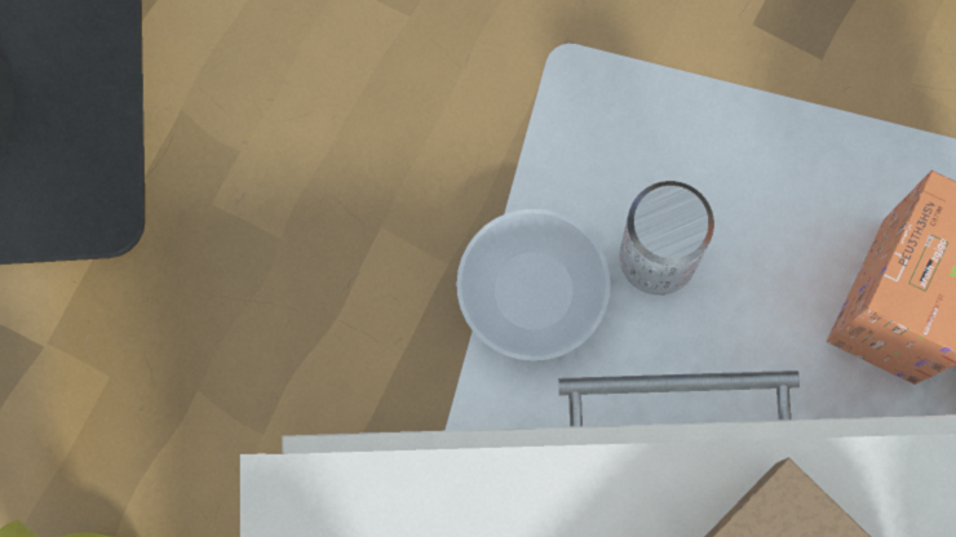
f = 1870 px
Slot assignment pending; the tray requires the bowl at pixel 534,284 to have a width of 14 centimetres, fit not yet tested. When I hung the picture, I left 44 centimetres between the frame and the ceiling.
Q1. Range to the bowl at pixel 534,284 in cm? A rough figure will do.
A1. 127 centimetres

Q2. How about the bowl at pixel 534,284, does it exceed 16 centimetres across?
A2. no

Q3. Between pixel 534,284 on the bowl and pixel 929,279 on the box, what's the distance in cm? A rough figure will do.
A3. 28 centimetres

